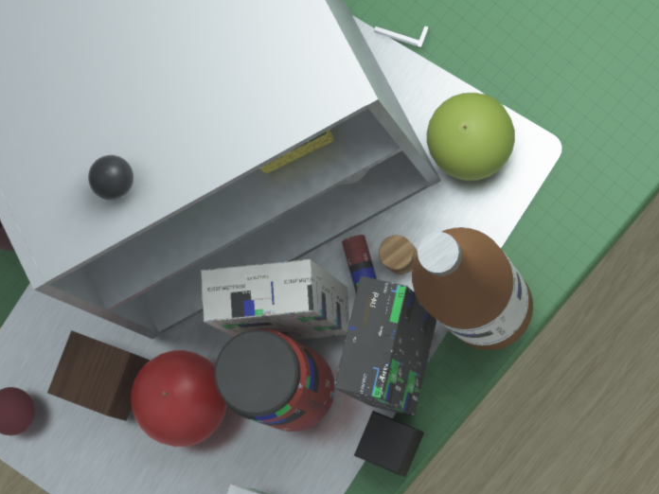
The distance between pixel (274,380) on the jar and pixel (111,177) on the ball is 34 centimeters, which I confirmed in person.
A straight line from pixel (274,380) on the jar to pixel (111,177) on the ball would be 34 centimeters long.
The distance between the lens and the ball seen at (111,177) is 208 centimeters.
